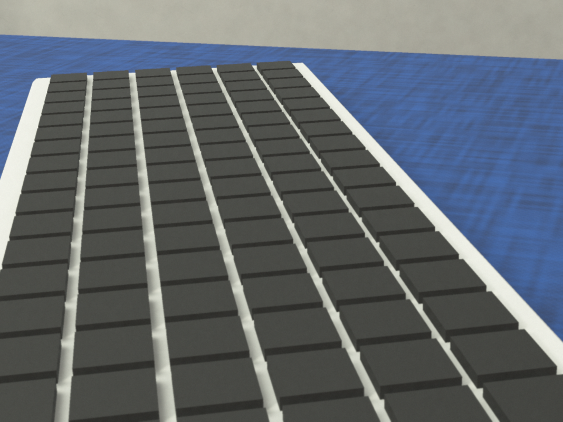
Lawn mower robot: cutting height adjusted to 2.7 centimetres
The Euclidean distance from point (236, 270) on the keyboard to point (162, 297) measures 2.6 centimetres.
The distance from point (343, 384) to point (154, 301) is 6.1 centimetres.
